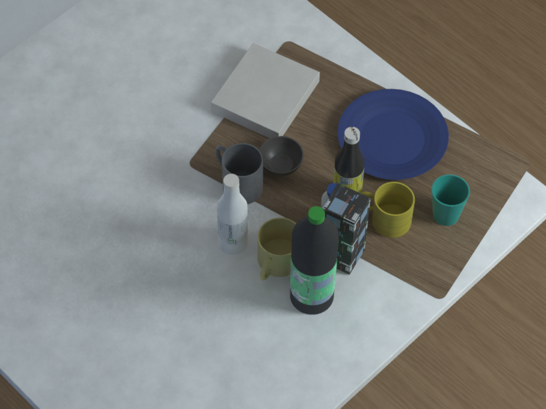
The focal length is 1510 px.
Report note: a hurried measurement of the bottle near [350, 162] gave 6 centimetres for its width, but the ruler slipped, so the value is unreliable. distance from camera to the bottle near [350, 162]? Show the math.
True size ≈ 5.9 cm
Edges: (335, 157), (364, 160)
Size in the image = √((364 - 335)² + (160 - 157)²) = 29 px
Depth = focal length · true size / size in the image = 1510 · 5.9 / 29 = 307.2 cm
